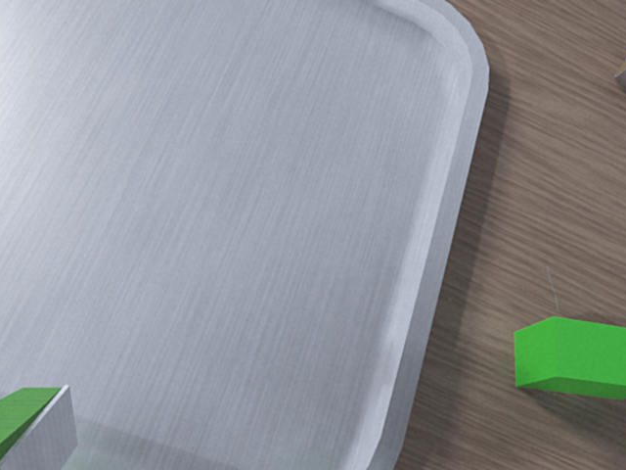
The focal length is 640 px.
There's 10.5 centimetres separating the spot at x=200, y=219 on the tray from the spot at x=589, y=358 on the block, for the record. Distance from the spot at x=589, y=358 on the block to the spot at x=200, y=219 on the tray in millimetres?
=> 105 millimetres.
